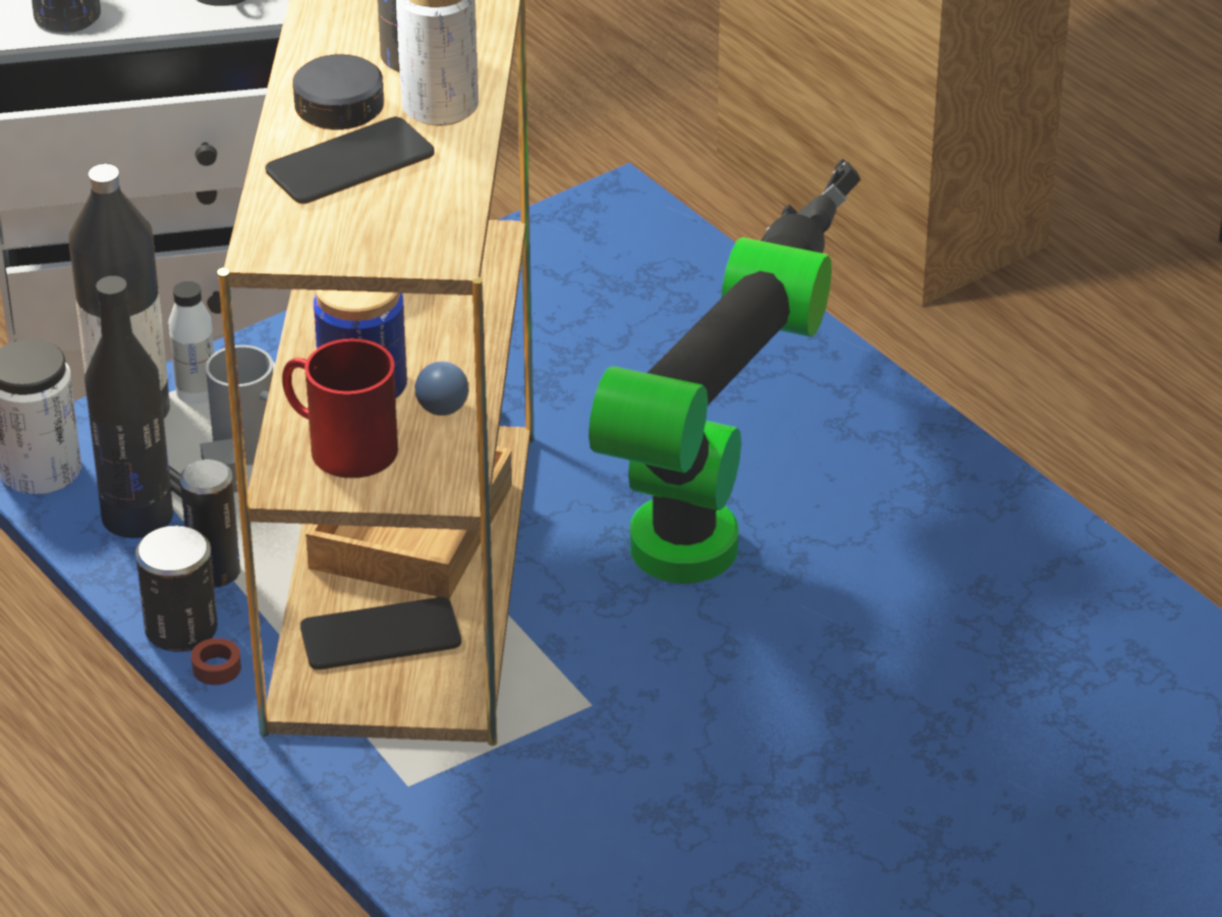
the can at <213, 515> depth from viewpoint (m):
3.61
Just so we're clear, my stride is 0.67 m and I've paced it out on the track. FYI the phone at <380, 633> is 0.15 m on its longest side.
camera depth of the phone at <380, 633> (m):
3.49
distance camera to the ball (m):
3.3
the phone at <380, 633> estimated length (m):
0.15
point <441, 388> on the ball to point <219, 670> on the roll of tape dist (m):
0.38
